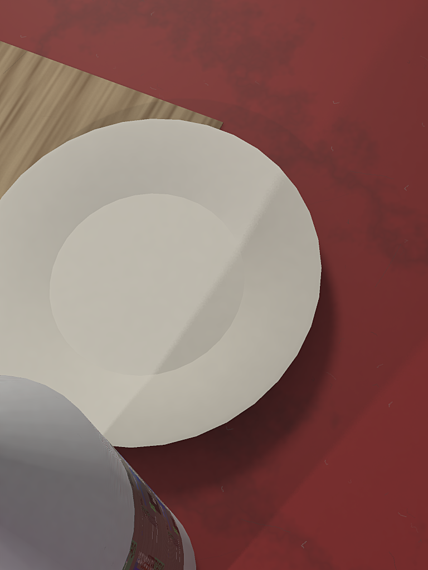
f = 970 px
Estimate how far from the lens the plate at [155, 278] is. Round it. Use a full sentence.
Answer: The distance between the lens and the plate at [155, 278] is 50 centimetres.
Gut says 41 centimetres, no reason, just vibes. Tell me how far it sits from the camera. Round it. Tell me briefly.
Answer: The depth of the plate at [155, 278] is 50 centimetres.
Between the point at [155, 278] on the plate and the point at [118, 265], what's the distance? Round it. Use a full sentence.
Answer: The straight-line distance between the point at [155, 278] on the plate and the point at [118, 265] is 2 centimetres.
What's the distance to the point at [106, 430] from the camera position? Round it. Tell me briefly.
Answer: The point at [106, 430] sits 46 centimetres from the camera.
